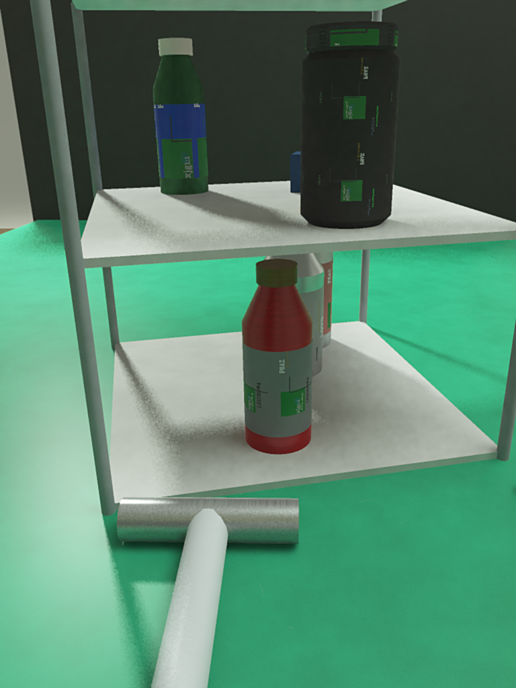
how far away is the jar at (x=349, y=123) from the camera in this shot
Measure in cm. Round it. 38
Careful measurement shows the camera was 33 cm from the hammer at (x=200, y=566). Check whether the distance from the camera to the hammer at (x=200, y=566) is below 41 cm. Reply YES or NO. YES
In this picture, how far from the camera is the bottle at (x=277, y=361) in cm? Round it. 44
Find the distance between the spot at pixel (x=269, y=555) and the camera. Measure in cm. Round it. 37
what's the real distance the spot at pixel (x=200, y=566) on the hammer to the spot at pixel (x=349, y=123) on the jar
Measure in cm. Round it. 28
